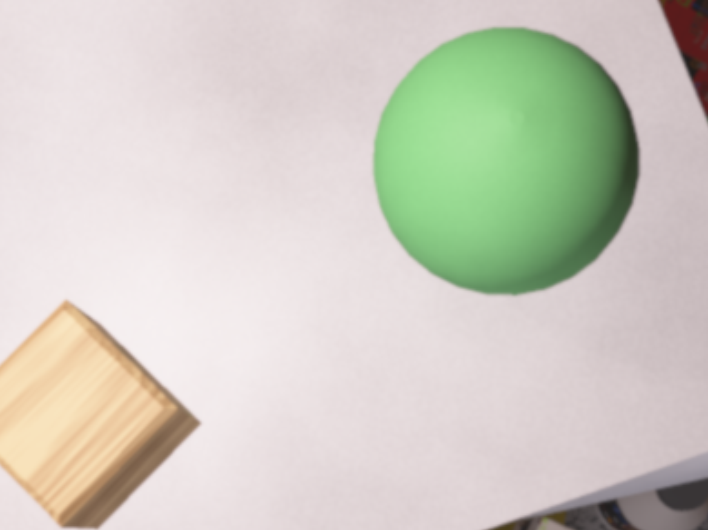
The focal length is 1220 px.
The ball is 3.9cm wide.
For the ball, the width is 3.9cm.
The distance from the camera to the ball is 17.1cm.
